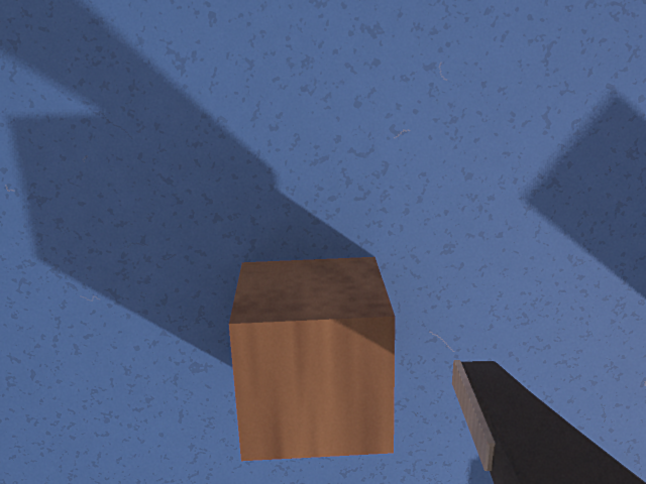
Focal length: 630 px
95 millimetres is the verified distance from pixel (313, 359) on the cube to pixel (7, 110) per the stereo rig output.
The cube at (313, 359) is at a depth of 137 millimetres.
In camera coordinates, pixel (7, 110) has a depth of 151 millimetres.
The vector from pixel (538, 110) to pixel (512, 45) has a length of 18 millimetres.
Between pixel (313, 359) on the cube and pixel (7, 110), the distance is 95 millimetres.
